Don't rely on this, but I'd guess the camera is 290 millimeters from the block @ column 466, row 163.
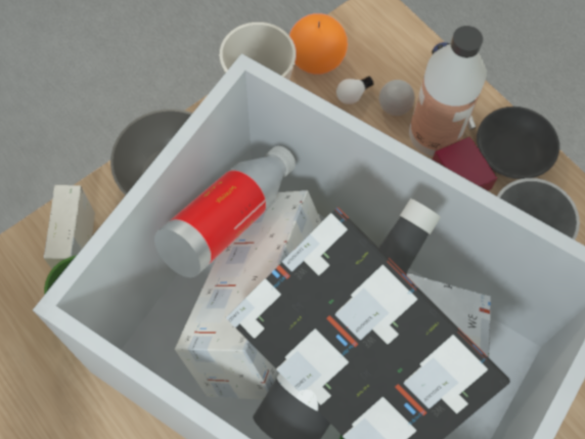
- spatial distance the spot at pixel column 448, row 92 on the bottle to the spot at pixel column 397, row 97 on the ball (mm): 116
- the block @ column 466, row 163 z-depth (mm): 940
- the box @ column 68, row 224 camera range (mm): 857
